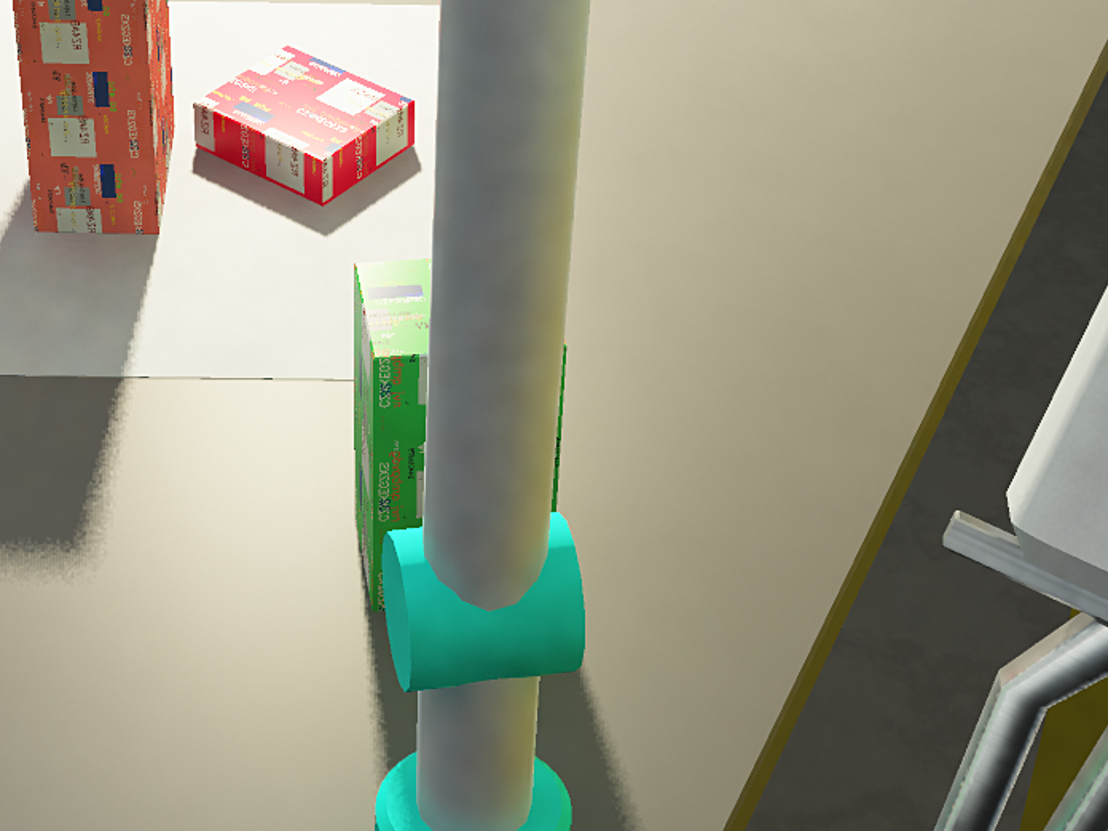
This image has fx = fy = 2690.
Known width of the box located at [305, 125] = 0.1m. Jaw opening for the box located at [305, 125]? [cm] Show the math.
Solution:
Actual size = 10.0 cm (your figure)
No estimate is needed, so the answer is 10.0 cm.
